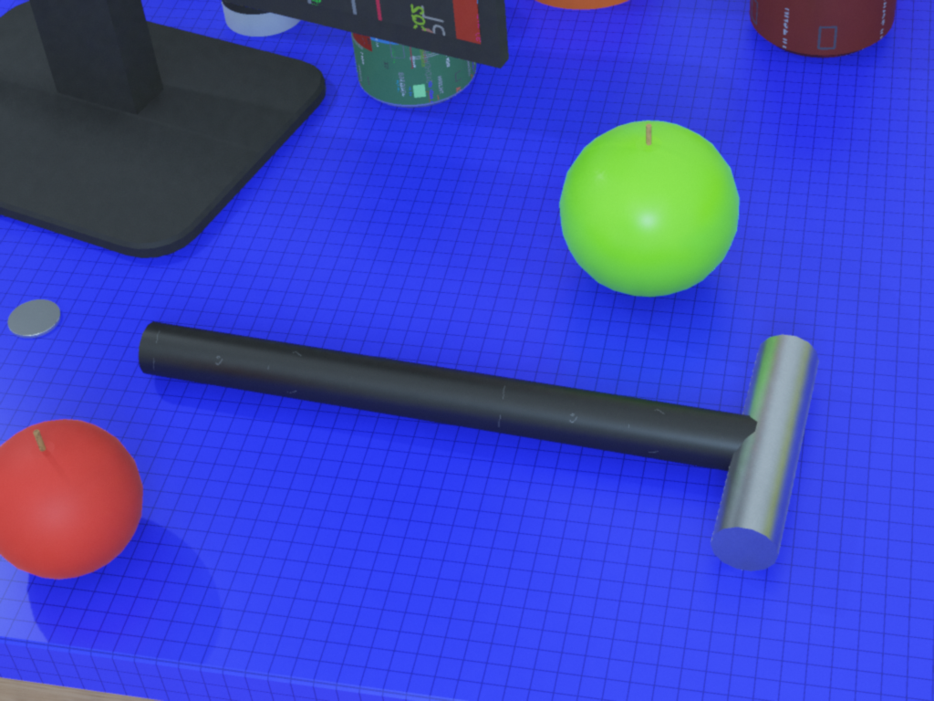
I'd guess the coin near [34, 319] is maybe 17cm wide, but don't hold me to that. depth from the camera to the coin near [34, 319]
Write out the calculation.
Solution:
Actual size ~ 2.5 cm
Opposite edges: (8, 327), (59, 310)
Size in pixels = sqrt((59 - 8)**2 + (327 - 310)**2) = 54 px
Focal length ~ 1680 px
Depth = focal length * actual size / size in pixels = 1680 * 2.5 / 54 = 77.8 cm
